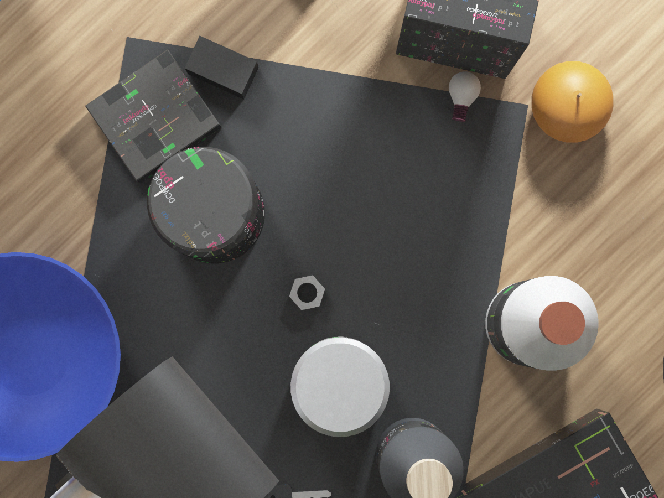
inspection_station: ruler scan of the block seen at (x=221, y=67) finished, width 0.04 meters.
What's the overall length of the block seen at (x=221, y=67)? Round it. 0.07 meters
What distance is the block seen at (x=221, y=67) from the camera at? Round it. 1.58 meters
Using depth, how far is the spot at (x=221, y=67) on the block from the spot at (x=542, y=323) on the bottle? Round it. 0.45 meters
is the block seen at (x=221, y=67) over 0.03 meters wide yes
